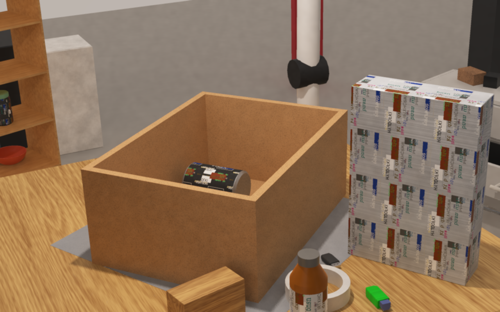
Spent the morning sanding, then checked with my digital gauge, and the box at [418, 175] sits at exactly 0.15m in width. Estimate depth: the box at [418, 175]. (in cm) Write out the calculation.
Real size ≈ 15.0 cm (given)
Edge pixels: (349, 173), (485, 186)
Size in pixels = sqrt((485 - 349)^2 + (186 - 173)^2) = 137 px
Focal length ≈ 810 px
Distance from the camera = focal length * real size / size in pixels = 810 * 15.0 / 137 = 88.7 cm
